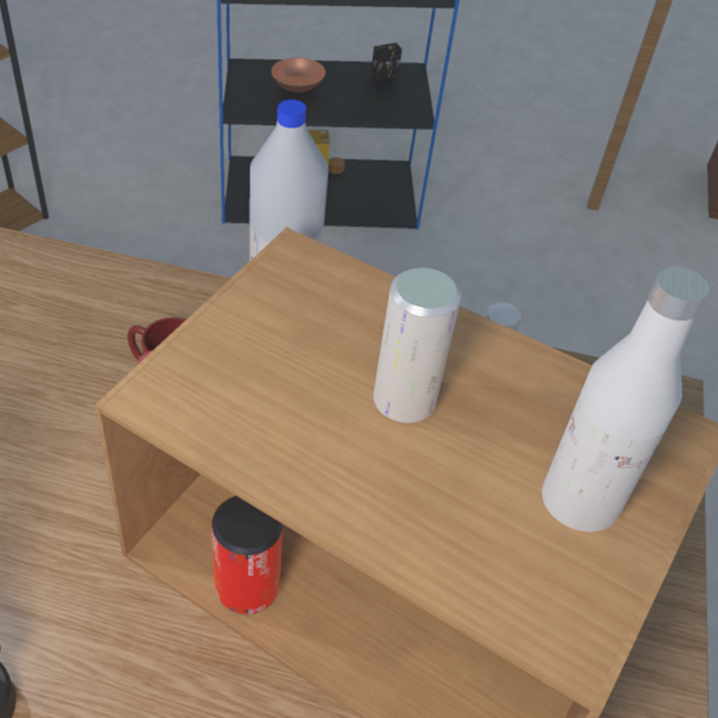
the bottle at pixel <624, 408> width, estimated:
0.058 m
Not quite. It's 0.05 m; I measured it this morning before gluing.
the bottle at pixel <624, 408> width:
0.05 m
